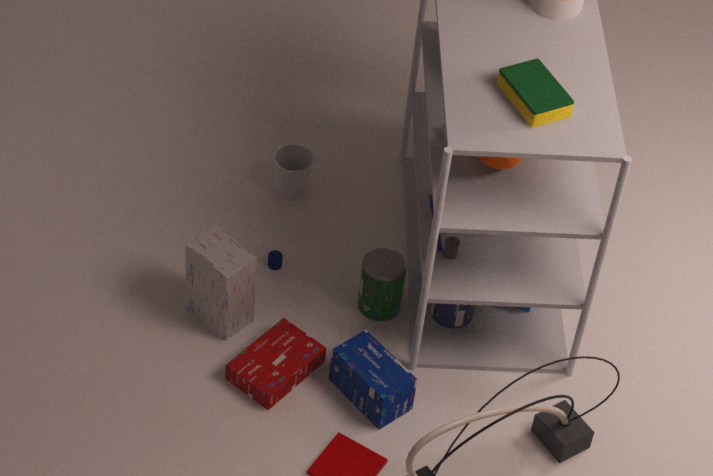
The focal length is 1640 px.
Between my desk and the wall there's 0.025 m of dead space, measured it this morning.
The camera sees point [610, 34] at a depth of 3.4 m.
